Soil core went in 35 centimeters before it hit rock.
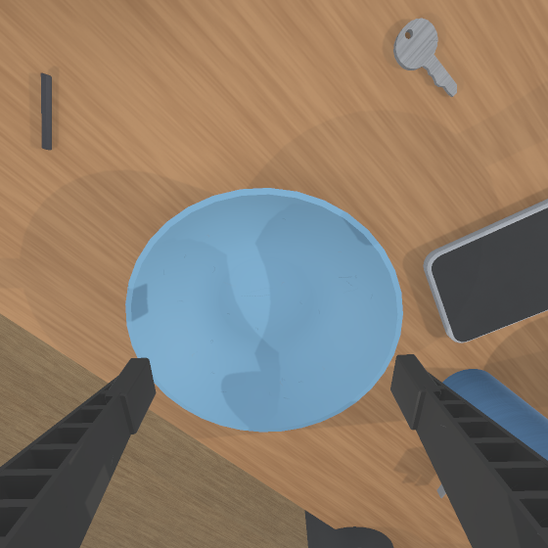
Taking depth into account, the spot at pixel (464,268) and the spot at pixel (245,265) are 14.1 centimeters apart.
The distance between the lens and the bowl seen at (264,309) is 19.8 centimeters.
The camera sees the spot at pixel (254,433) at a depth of 24.4 centimeters.
